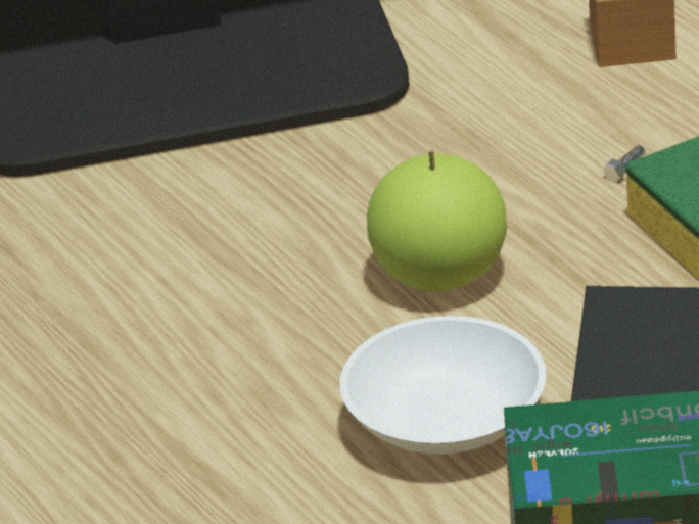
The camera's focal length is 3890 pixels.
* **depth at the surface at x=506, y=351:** 173 cm.
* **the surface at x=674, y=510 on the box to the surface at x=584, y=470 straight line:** 4 cm.
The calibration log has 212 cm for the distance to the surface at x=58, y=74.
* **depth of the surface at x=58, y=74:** 212 cm.
